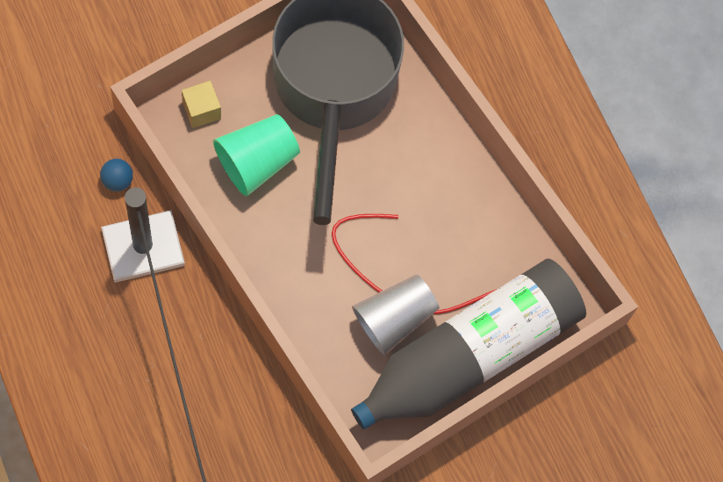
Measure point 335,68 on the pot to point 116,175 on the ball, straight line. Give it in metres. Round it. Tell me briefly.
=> Close to 0.3 m.
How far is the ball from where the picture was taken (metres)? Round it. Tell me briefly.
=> Its depth is about 2.4 m.
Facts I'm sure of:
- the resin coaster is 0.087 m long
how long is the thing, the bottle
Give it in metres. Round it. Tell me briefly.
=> It's about 0.3 m long.
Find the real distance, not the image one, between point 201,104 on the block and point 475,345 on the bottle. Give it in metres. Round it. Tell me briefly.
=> Roughly 0.5 m.
